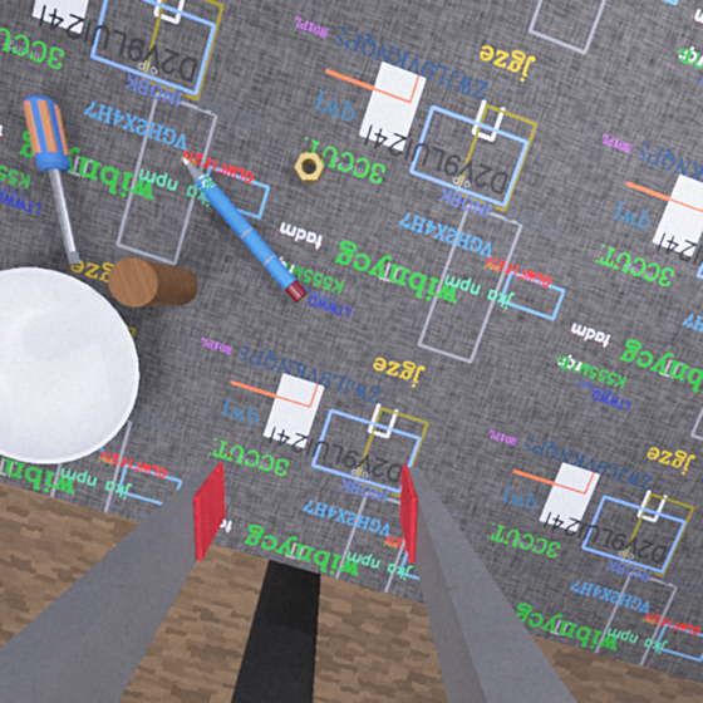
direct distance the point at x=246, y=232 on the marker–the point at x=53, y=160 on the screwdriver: 0.147 meters
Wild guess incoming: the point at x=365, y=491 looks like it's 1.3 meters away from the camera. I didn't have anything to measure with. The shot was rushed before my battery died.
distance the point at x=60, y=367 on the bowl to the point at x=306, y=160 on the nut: 0.261 meters
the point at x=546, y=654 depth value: 1.33 meters
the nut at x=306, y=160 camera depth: 0.324 meters
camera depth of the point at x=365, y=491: 0.367 meters
